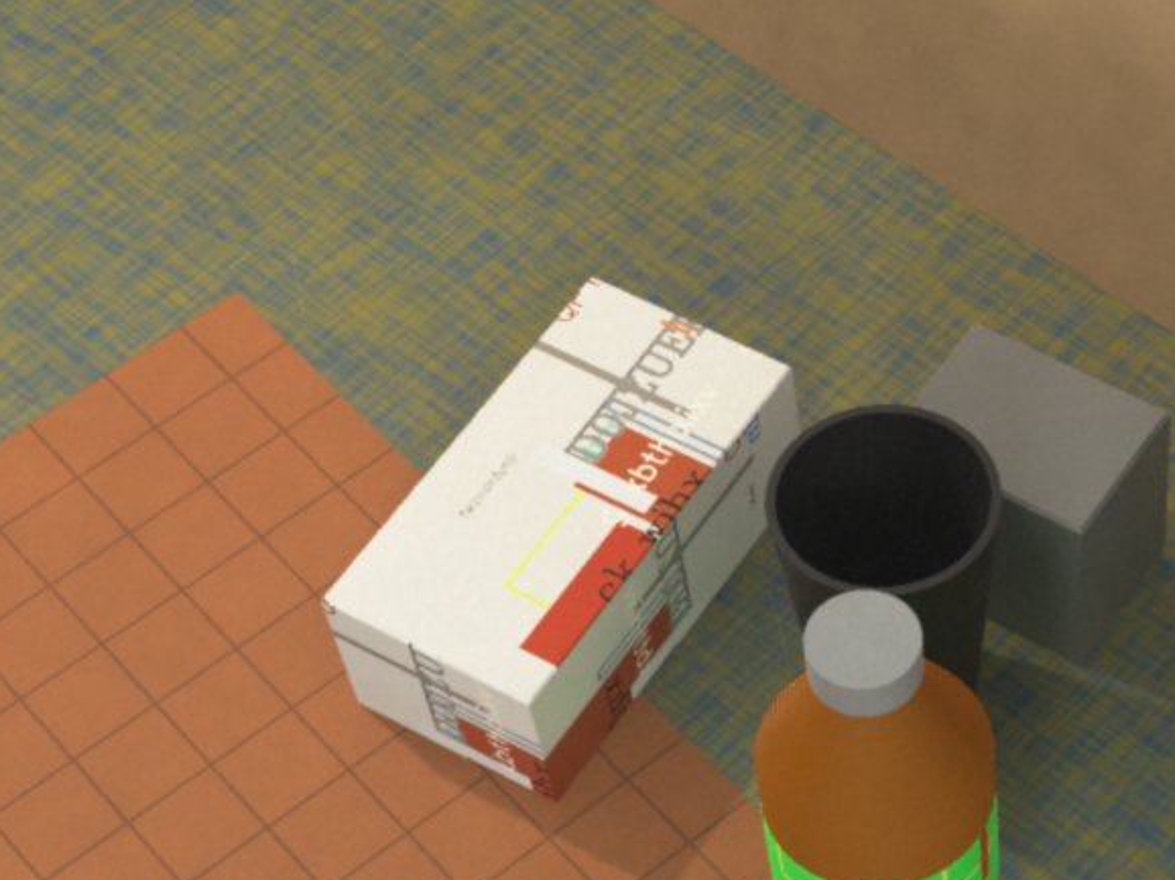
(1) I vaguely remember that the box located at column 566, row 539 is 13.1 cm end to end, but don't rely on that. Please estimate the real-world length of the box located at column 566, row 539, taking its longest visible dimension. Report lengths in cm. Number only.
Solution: 15.8
